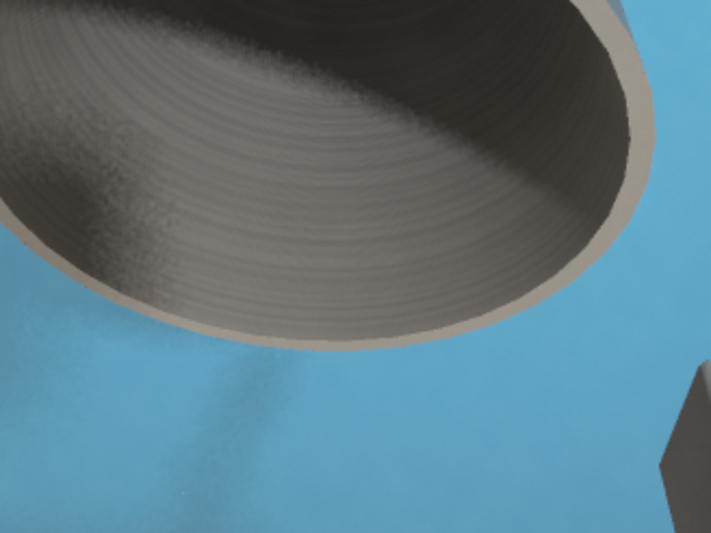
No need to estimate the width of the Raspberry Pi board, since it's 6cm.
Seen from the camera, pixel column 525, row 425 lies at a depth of 40cm.
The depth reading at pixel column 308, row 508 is 47cm.
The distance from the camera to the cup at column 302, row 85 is 20cm.
